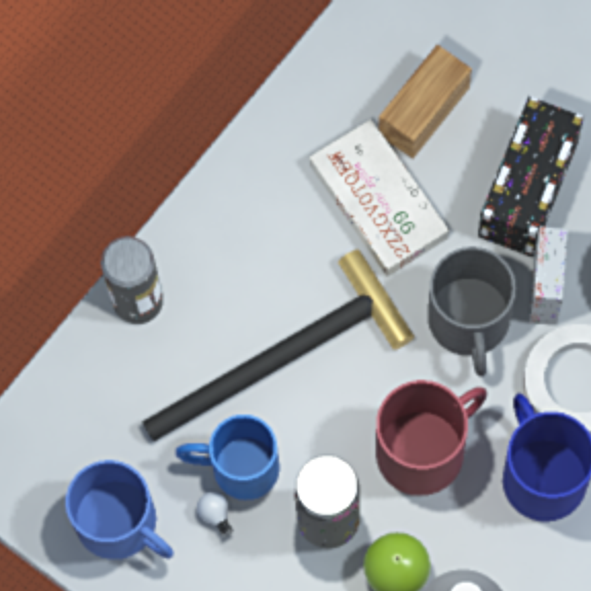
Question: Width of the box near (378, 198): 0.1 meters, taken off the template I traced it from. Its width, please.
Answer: 0.1 meters

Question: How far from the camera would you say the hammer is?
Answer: 3.43 meters

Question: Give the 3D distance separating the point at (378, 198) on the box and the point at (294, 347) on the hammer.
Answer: 0.23 meters

